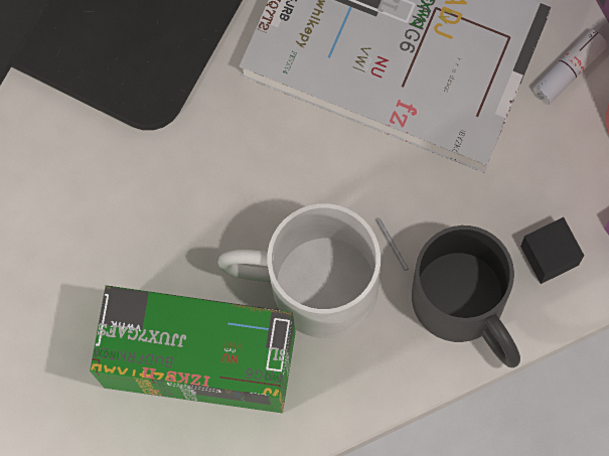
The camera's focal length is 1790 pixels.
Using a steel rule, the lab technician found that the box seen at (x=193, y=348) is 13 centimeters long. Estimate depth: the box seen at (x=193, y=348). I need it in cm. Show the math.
Actual size = 13.0 cm (from the question)
Edges: (95, 335), (290, 363)
Apparent size = sqrt((290 - 95)^2 + (363 - 335)^2) = 197 px
Depth = focal length * actual size / apparent size = 1790 * 13.0 / 197 = 118.1 cm
